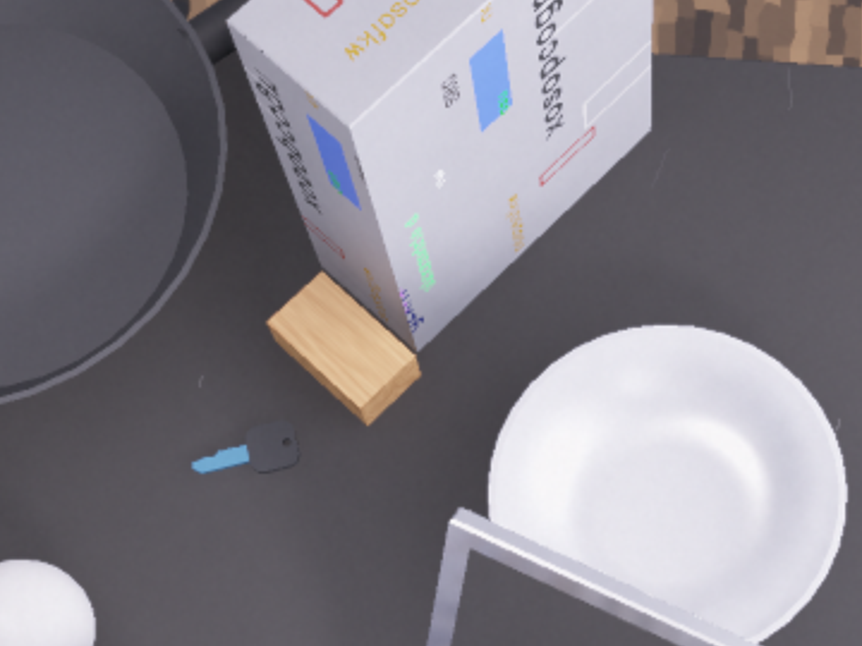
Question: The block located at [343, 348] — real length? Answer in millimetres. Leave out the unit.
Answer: 63

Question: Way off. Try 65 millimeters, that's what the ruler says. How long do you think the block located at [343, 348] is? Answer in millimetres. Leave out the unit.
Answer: 65

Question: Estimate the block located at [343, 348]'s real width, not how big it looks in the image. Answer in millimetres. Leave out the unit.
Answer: 37

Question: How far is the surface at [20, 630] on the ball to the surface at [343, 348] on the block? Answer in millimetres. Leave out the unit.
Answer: 189

